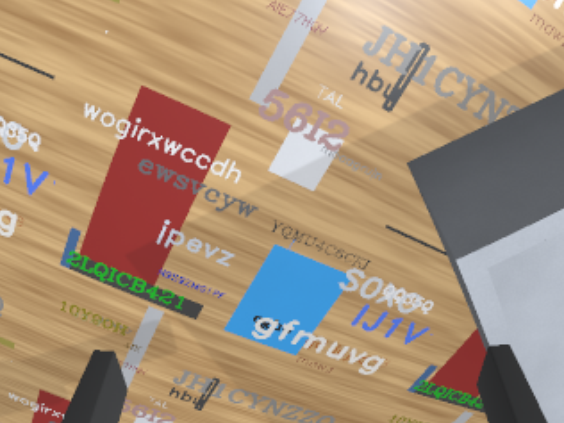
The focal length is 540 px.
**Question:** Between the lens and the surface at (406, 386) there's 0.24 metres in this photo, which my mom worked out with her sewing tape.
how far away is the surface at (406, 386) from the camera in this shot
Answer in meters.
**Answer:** 0.24 metres.

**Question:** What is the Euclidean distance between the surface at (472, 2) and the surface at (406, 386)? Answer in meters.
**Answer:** Around 0.172 metres.

